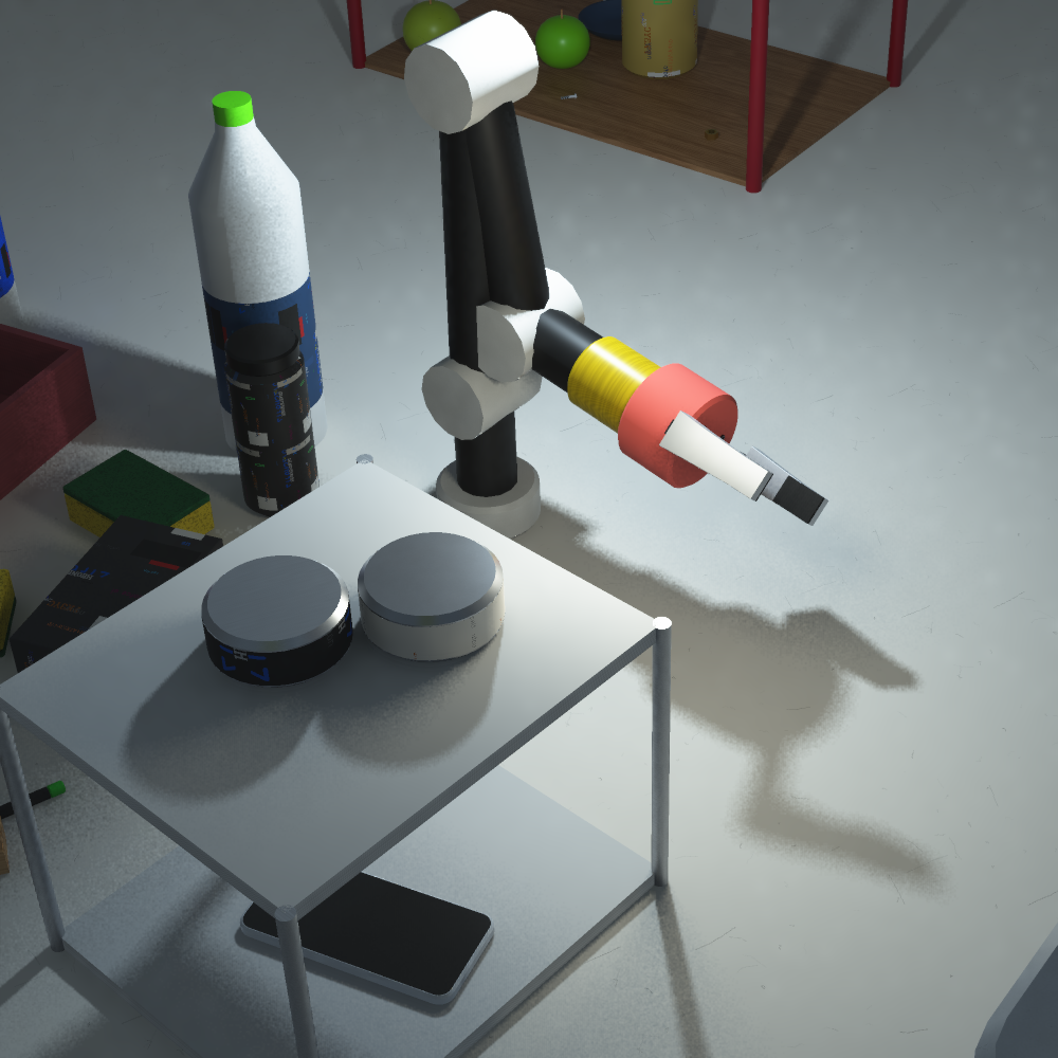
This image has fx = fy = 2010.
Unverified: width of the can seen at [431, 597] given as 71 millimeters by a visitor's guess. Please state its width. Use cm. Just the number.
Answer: 8.3
